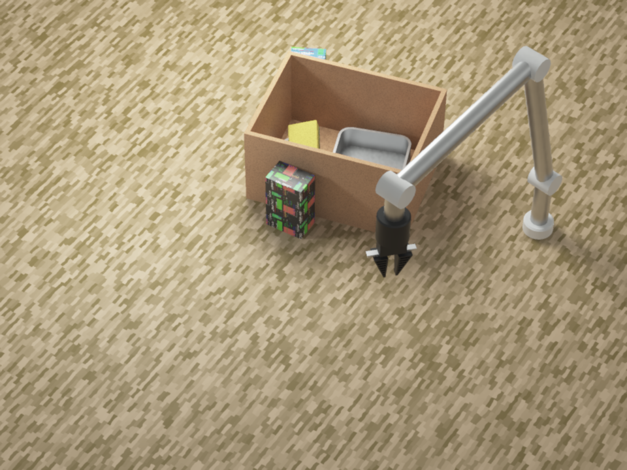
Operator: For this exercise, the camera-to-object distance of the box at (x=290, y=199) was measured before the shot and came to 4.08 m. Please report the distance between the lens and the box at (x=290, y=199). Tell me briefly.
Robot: Along the camera's viewing axis, the box at (x=290, y=199) is 4.08 m out.
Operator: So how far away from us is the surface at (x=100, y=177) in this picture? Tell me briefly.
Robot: In camera coordinates, the surface at (x=100, y=177) has a depth of 4.29 m.
